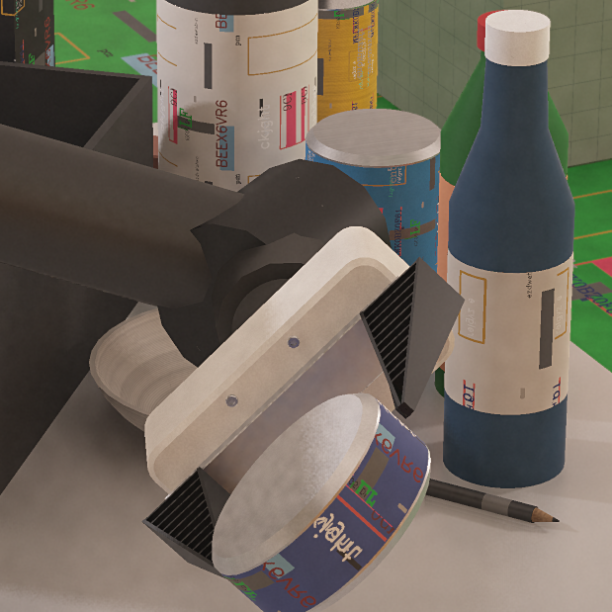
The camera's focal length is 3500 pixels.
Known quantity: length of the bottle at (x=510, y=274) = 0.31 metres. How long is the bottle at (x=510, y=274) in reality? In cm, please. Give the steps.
Actual size ~ 31.0 cm (as stated)
There's nothing to calculate: the length is 31.0 cm.
